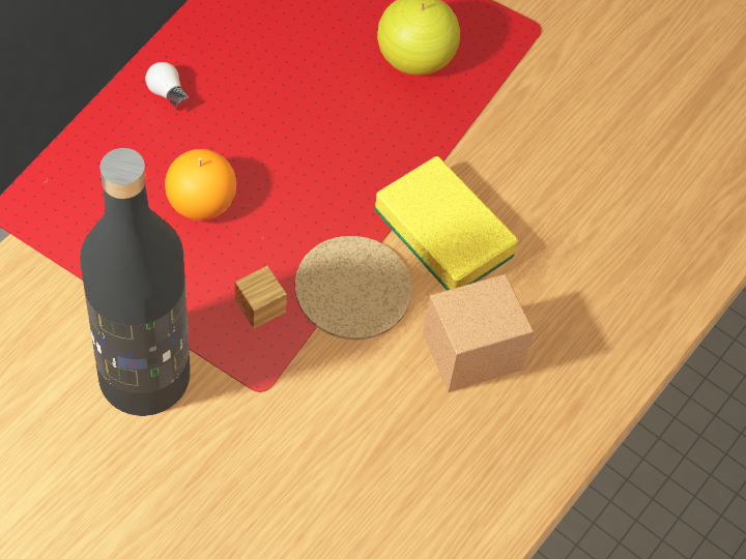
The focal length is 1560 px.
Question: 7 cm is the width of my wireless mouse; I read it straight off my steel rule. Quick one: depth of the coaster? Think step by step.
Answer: Physical size ≈ 9.8 cm
Endpoints: (295, 287), (410, 287)
Apparent size = 410 - 295 = 115 px
Distance from the camera = focal length · physical size / apparent size = 1560 · 9.8 / 115 = 132.9 cm
